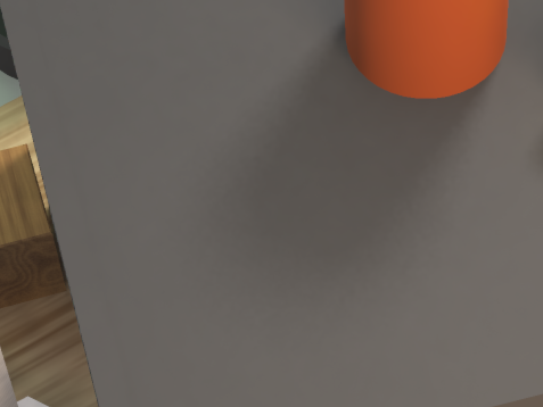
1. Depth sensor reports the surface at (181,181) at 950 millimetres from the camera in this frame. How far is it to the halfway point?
It works out to 475 millimetres.
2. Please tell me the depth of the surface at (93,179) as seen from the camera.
Depth: 953 millimetres.
